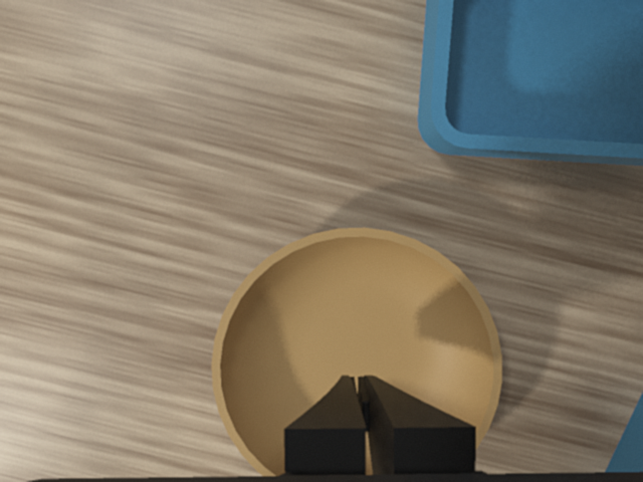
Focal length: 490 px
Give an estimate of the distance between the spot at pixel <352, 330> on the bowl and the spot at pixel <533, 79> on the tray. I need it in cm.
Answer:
Approximately 11.4 centimeters.
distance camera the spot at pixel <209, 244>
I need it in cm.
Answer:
Approximately 19 centimeters.
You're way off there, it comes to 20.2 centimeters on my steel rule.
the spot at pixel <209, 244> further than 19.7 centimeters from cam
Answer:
Yep.
